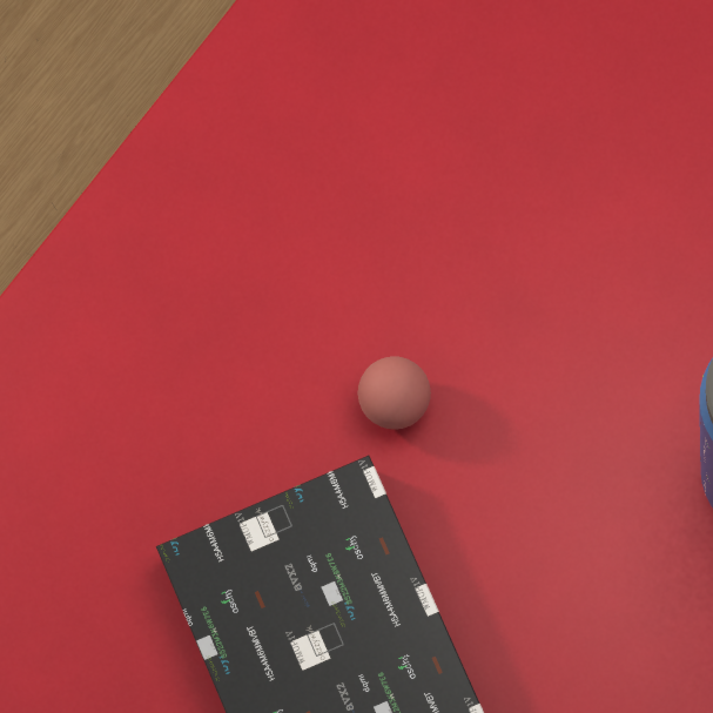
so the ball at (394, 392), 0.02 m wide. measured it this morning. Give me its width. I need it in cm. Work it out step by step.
Actual span = 2.0 cm (as stated)
So the width is 2.0 cm.
